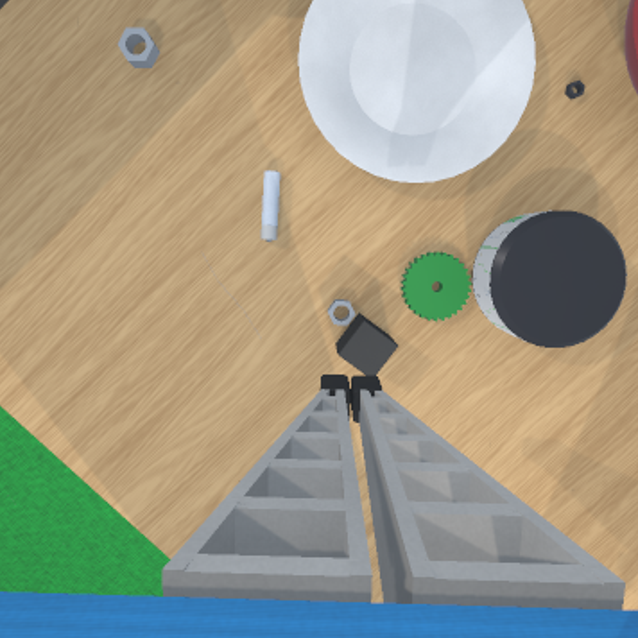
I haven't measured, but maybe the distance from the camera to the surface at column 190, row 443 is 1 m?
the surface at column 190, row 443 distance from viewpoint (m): 0.286
